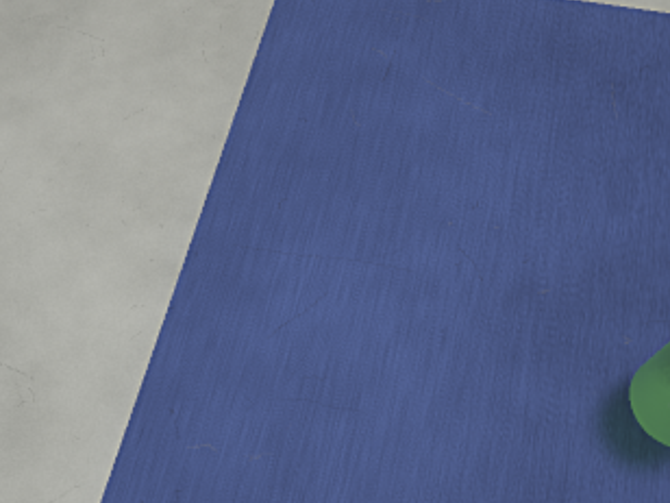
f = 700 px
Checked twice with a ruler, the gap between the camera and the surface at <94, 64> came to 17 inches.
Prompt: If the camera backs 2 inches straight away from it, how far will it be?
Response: 19 inches

